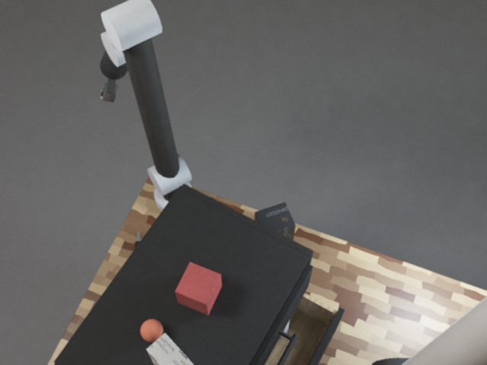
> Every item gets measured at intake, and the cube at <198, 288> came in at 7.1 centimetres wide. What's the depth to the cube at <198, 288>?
The depth is 117.5 centimetres.
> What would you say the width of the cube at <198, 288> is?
It's 7.1 centimetres, as stated.
